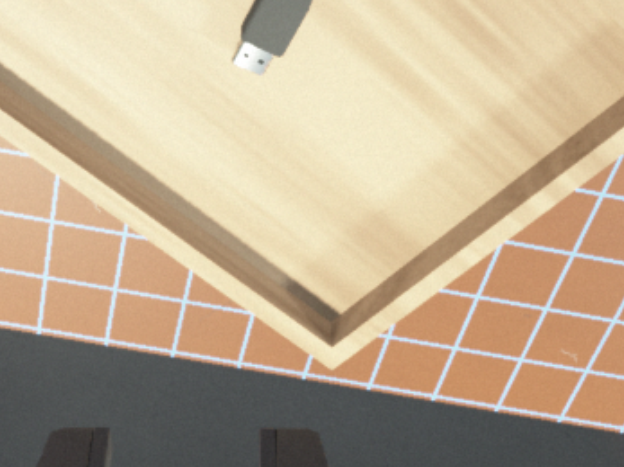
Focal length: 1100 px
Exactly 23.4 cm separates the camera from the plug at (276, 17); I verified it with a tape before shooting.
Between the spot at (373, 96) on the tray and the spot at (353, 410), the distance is 10.6 cm.
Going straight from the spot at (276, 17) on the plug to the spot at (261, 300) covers 7.6 cm.
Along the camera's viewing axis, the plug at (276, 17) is 23.4 cm out.
